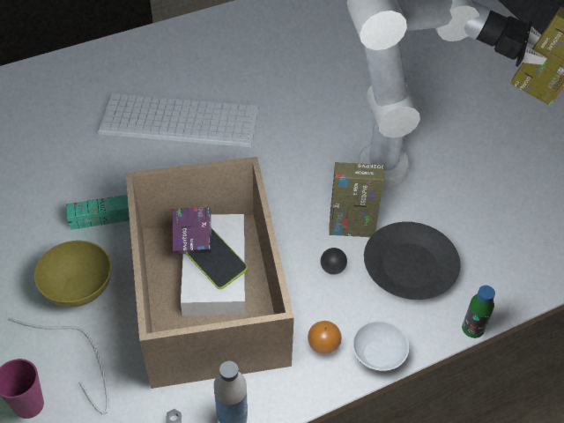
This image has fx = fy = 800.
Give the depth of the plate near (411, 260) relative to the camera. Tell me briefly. 1.65 metres from the camera.
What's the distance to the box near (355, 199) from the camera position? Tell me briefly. 1.6 metres from the camera.
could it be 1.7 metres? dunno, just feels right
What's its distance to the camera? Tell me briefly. Roughly 1.6 metres.
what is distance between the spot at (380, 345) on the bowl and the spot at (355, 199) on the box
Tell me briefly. approx 0.29 metres
